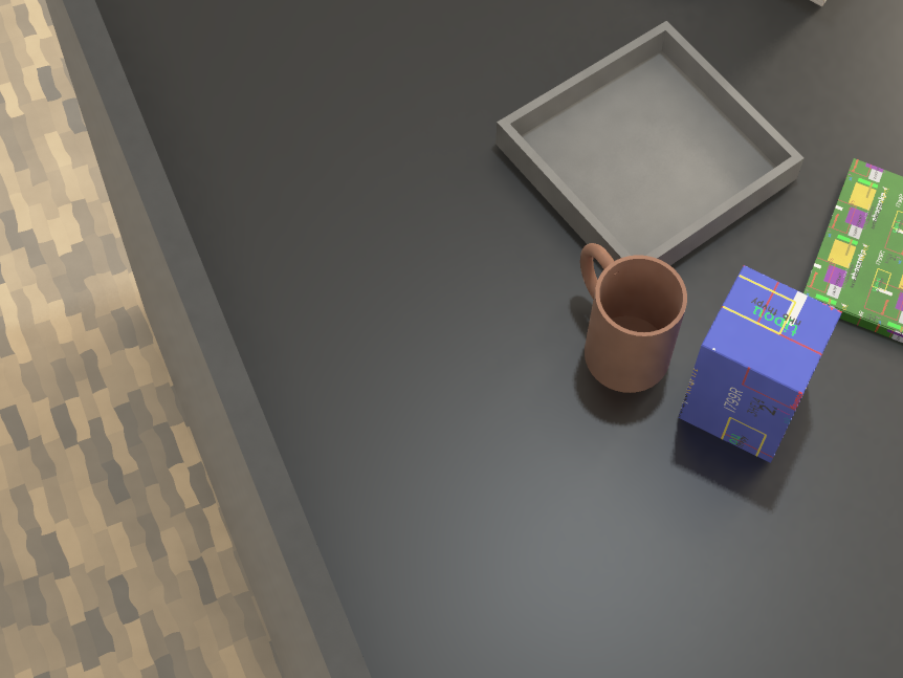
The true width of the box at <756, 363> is 3 in.
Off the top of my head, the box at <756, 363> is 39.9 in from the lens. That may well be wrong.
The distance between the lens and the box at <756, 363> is 42.1 in.
